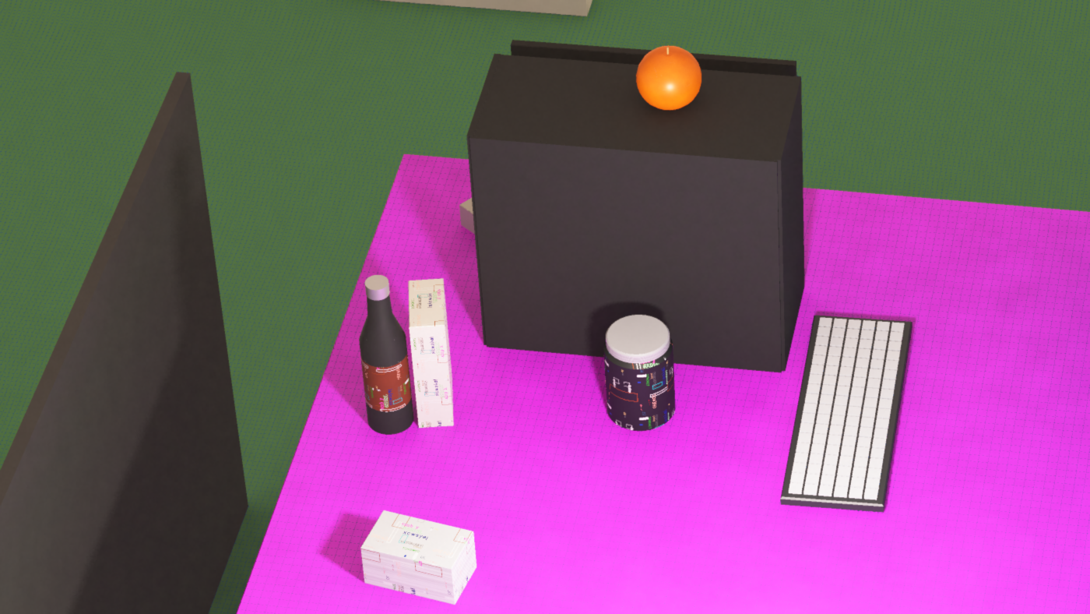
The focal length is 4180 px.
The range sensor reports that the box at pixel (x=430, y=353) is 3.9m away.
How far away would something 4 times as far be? 15.6m.
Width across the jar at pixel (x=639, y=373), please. Approximately 0.06m.
